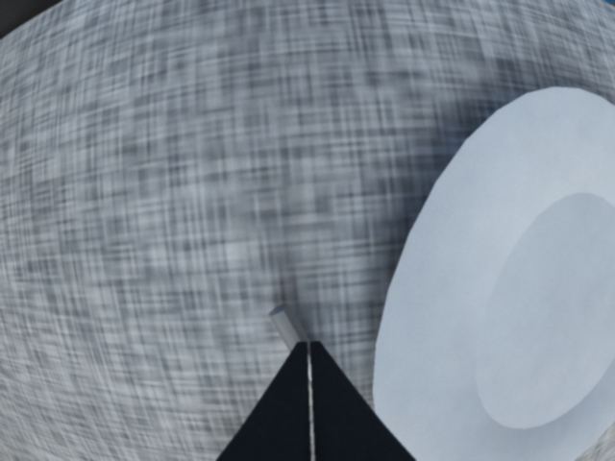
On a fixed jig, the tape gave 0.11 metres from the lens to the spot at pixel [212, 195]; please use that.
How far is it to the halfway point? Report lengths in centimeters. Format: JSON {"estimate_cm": 5.5}
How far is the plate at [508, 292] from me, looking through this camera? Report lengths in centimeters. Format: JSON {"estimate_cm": 10.9}
